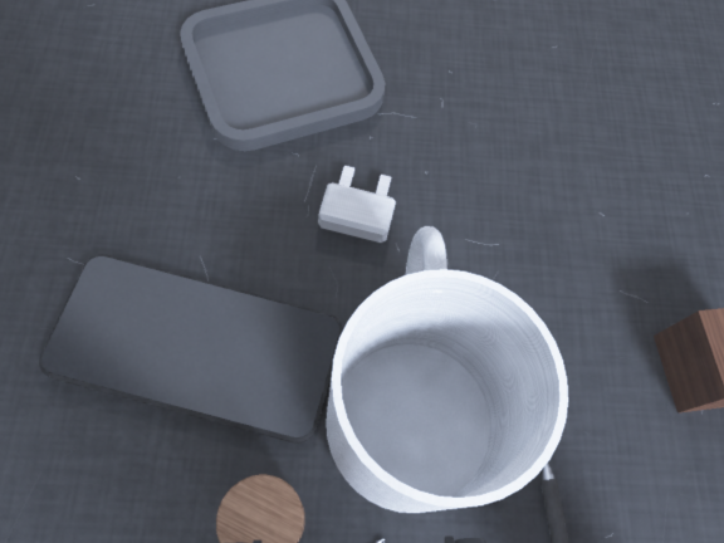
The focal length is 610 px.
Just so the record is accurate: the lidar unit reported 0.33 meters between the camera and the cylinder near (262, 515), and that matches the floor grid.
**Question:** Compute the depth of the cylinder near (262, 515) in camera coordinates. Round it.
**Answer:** 0.33 meters.

